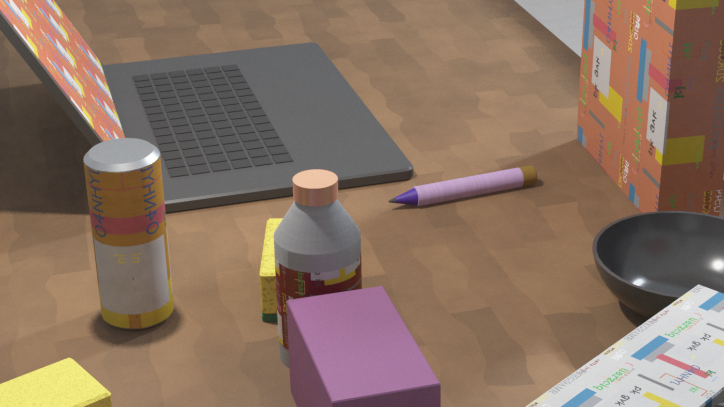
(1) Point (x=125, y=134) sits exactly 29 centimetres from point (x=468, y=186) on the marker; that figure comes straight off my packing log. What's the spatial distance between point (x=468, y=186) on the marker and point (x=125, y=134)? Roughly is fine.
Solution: 29 centimetres
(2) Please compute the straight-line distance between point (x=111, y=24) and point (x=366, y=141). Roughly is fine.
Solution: approximately 42 centimetres
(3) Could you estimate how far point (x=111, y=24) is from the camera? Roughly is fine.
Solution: approximately 139 centimetres
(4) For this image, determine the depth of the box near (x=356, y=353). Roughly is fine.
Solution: approximately 71 centimetres
